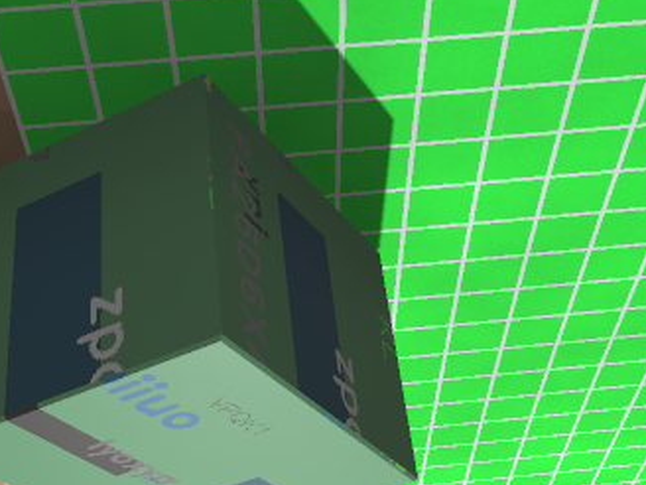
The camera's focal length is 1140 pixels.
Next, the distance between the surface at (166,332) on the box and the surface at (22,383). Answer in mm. Somewhere around 33 mm.
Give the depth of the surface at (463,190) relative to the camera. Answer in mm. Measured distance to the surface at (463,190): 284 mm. 284 mm from the camera.
